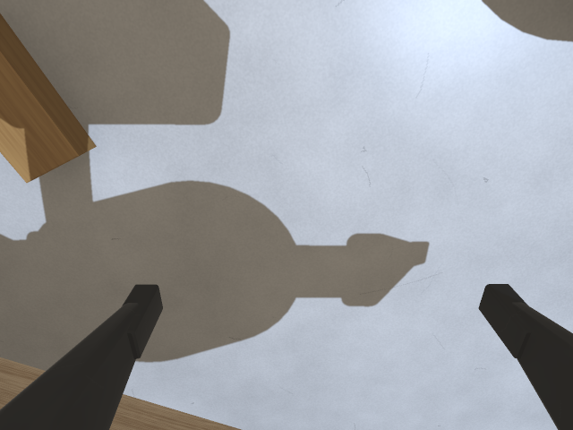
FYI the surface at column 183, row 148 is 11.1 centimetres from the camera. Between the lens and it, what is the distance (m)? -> 0.111 m
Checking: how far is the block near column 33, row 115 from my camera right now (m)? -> 0.096 m
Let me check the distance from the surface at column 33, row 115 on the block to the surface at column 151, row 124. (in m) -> 0.031 m
